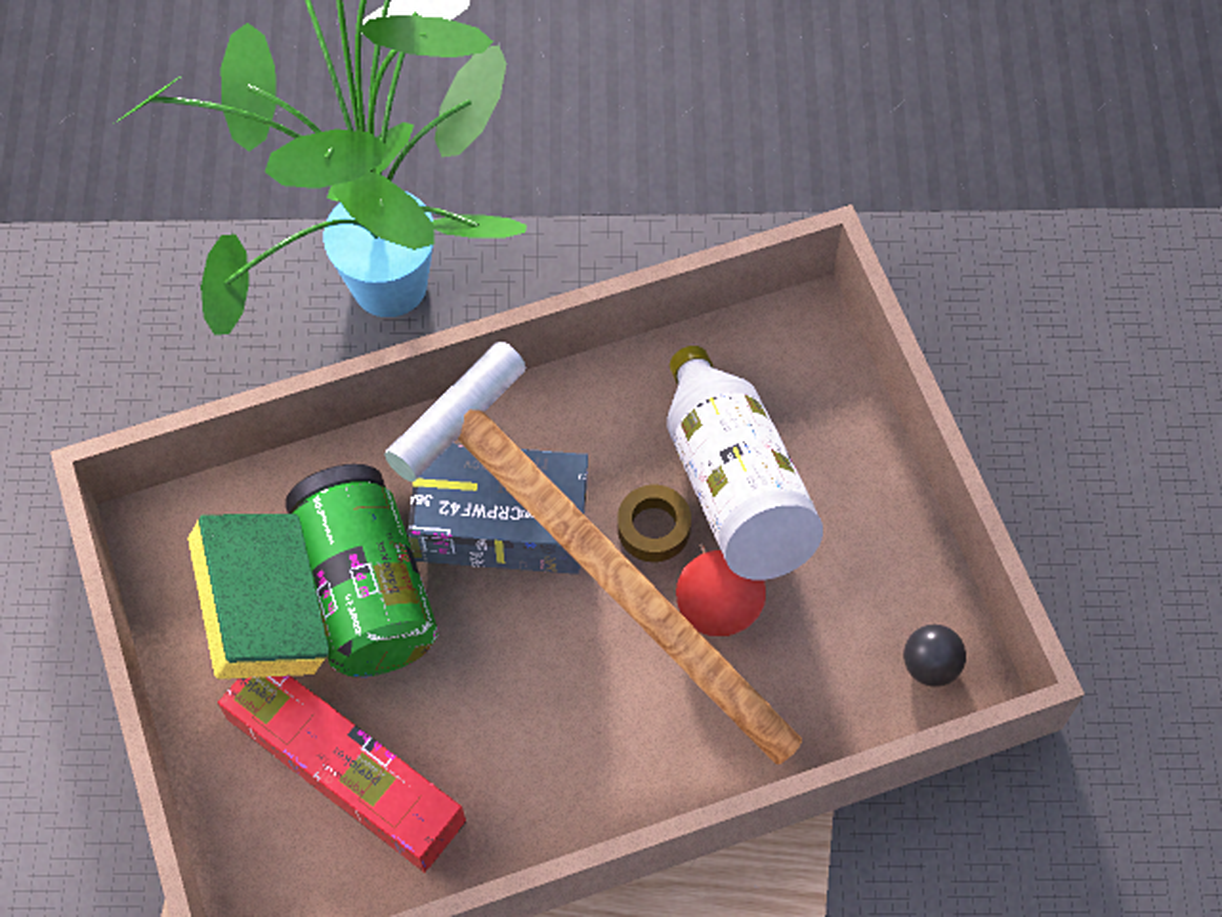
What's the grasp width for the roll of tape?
0.05 m
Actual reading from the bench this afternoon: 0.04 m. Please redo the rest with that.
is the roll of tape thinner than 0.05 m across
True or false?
True
